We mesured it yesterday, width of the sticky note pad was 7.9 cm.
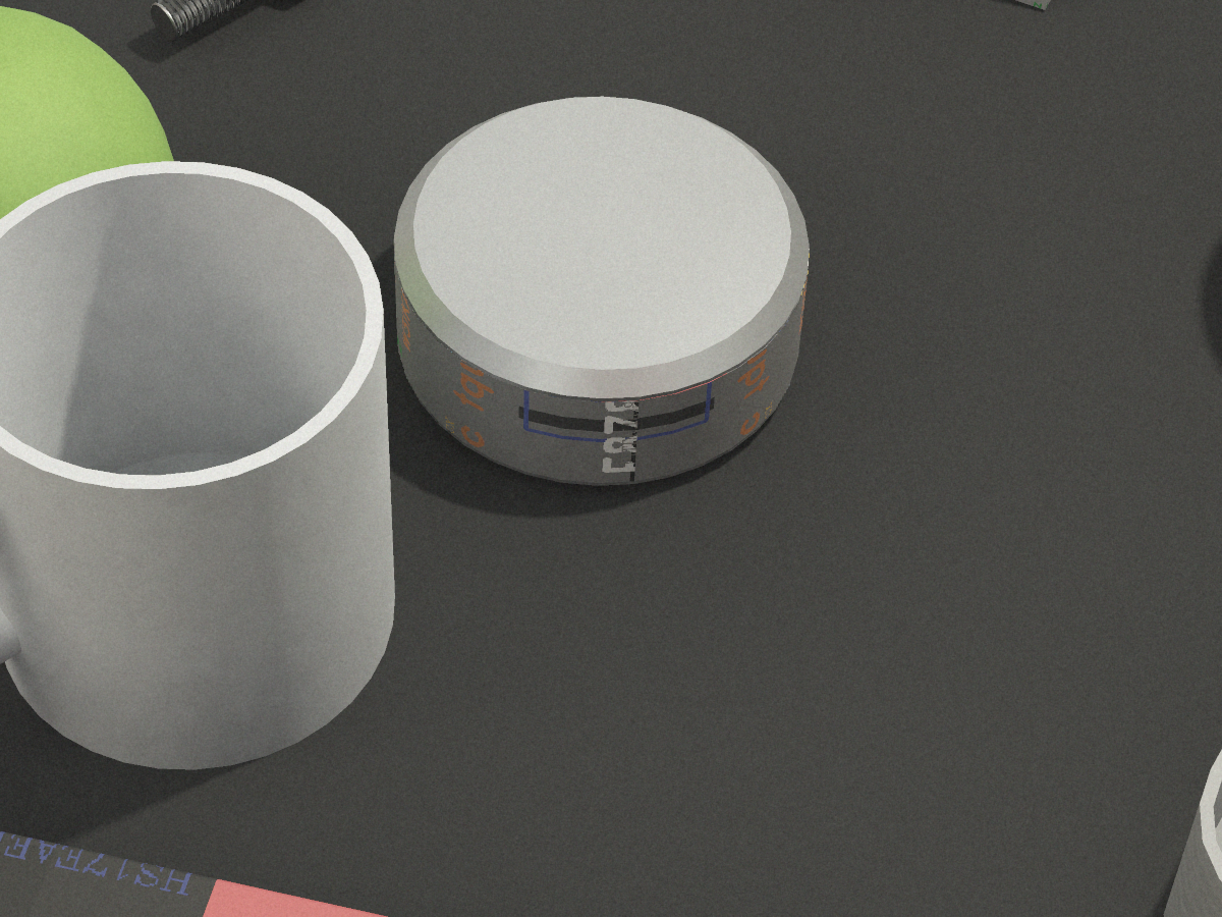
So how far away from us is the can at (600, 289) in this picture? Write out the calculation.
True size: about 8.3 cm
Opposite edges: (395, 291), (804, 291)
Size in the image = 804 - 395 = 409 px
Focal length: about 3030 px
Distance from the camera = focal length * true size / size in the image = 3030 * 8.3 / 409 = 61.5 cm
